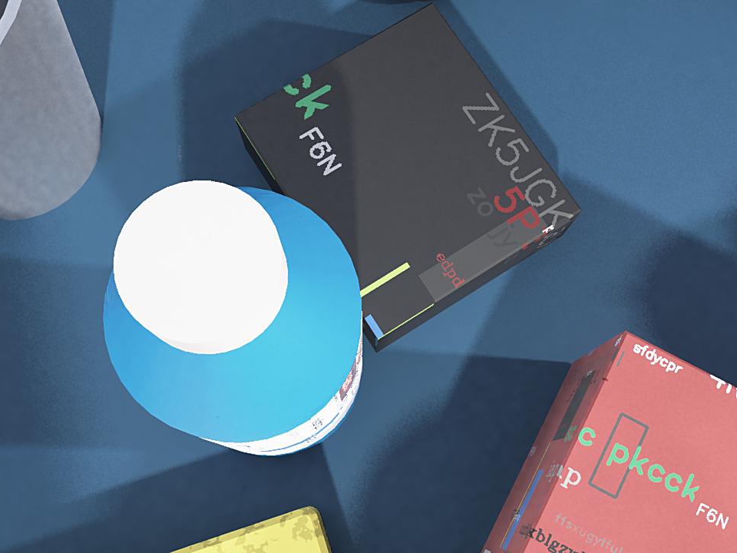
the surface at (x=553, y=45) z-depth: 13 inches
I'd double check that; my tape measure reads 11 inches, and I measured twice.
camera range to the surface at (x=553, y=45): 11 inches
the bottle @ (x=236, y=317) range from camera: 5 inches
